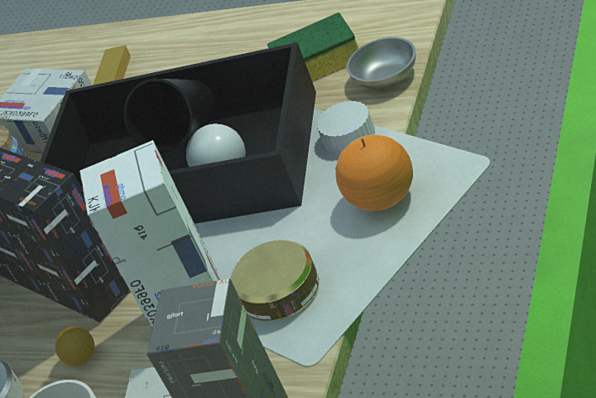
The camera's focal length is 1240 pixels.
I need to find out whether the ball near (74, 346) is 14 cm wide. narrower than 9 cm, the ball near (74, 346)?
yes
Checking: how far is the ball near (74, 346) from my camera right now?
124 cm
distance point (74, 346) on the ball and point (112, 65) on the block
52 cm
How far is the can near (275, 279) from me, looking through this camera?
121 cm
